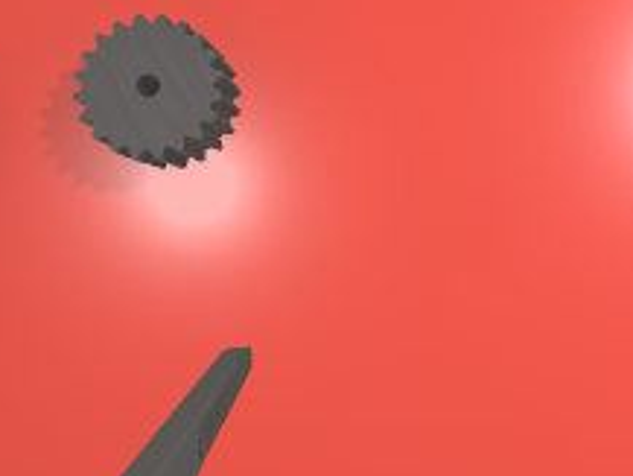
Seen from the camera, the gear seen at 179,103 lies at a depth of 9 in.
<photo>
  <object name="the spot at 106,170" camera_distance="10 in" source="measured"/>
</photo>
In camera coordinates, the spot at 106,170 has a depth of 10 in.
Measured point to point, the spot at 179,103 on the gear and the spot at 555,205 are 4 in apart.
